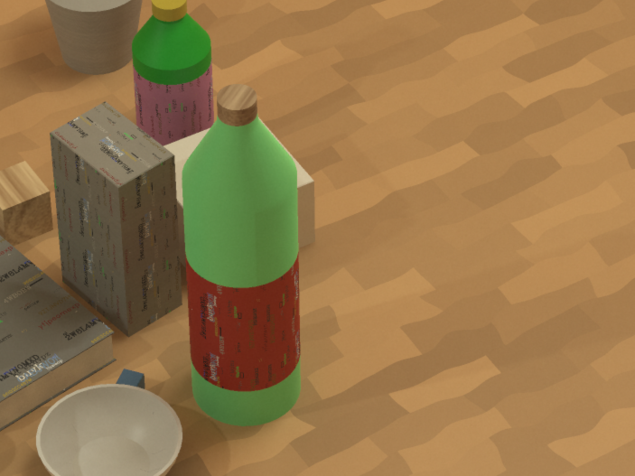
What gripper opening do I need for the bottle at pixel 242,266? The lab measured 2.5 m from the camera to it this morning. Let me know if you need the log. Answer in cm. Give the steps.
Distance ≈ 250.0 cm (from the question)
Opposite edges: (185, 256), (298, 253)
Apparent size = sqrt((298 - 185)^2 + (256 - 253)^2) = 113 px
Focal length ≈ 3150 px
Actual size = distance * apparent size / focal length = 250.0 * 113 / 3150 = 9.0 cm
